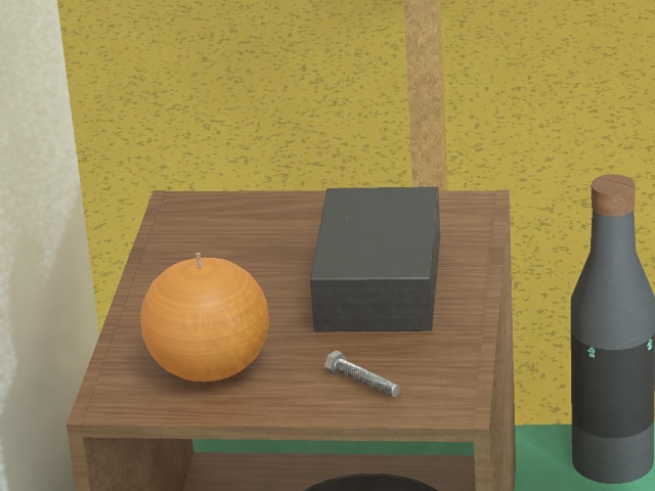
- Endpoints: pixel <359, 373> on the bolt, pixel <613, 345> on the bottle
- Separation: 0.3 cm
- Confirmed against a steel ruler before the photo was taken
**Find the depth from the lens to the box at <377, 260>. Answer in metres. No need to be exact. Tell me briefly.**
Roughly 1.4 m from the viewpoint.

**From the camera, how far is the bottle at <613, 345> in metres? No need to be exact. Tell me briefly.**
1.6 m or so.

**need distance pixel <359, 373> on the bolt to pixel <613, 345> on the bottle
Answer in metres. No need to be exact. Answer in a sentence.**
Roughly 0.3 m. The 0.3 cm figure must have the wrong number or unit.

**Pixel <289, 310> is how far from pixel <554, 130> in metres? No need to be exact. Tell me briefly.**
Around 2.4 m.

